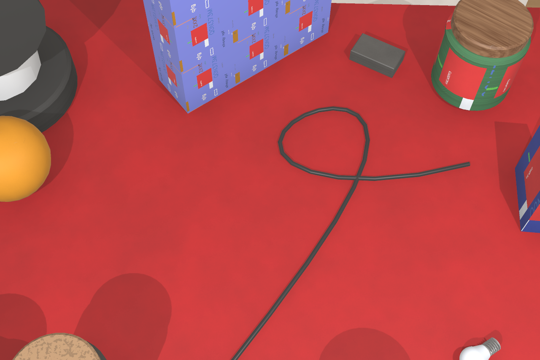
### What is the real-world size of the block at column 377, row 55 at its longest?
It's about 2 in long.

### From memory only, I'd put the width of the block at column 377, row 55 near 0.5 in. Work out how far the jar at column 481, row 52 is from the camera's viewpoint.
It's 25.8 in away.

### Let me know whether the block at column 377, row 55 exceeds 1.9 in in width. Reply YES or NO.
NO.

